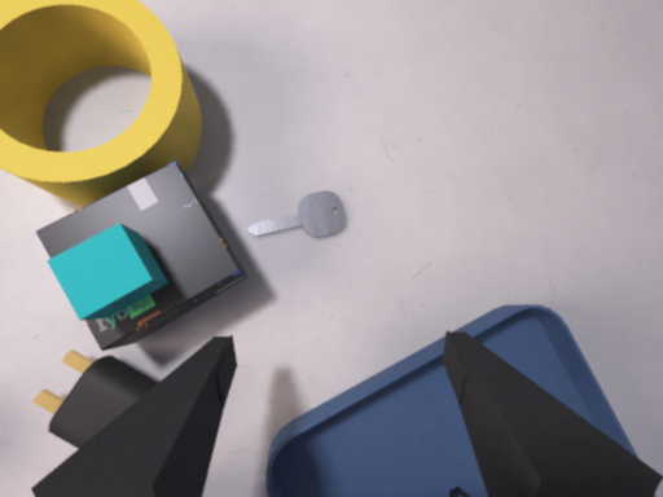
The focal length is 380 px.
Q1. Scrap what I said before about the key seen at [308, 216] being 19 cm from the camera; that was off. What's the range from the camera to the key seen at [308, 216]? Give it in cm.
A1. 23.2 centimetres

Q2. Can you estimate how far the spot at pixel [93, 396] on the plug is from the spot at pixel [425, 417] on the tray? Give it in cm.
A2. 17.4 centimetres

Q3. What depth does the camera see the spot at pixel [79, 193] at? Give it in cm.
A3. 19.1 centimetres

